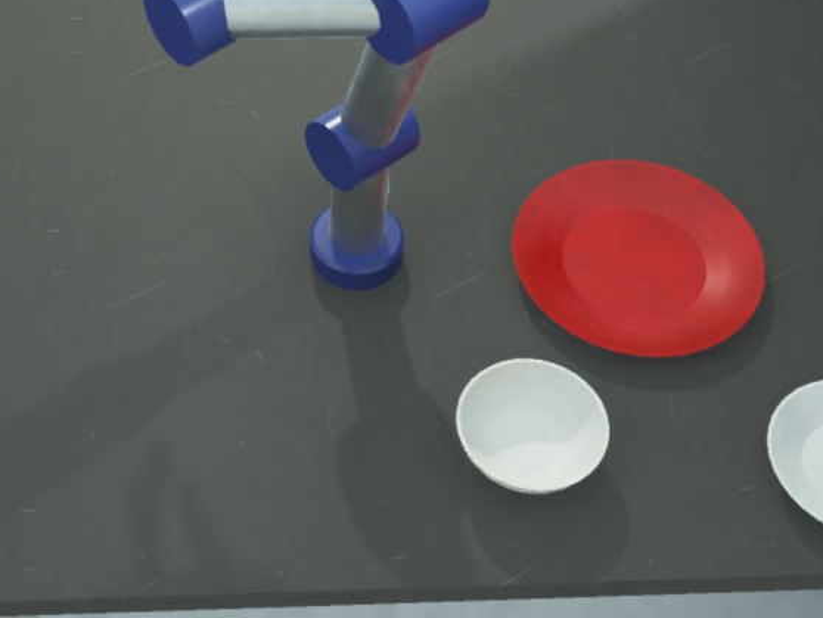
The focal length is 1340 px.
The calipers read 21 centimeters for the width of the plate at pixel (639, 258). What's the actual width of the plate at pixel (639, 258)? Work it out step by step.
Actual size ~ 21.0 cm, as given
So the width is 21.0 cm.
